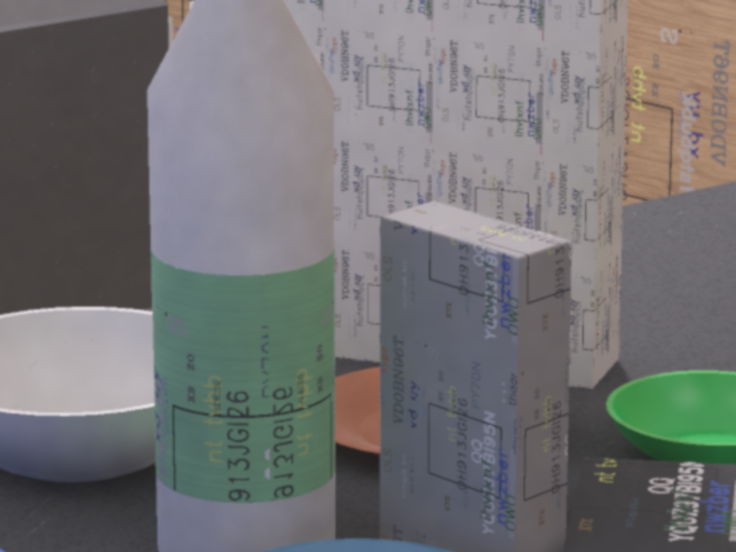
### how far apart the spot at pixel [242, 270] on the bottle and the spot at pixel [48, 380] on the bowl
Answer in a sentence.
In the real scene, the spot at pixel [242, 270] on the bottle and the spot at pixel [48, 380] on the bowl are separated by 0.29 m, point to point.

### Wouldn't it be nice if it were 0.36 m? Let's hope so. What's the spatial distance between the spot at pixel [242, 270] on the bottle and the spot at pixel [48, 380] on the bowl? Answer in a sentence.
Going straight from the spot at pixel [242, 270] on the bottle to the spot at pixel [48, 380] on the bowl covers 0.29 m.

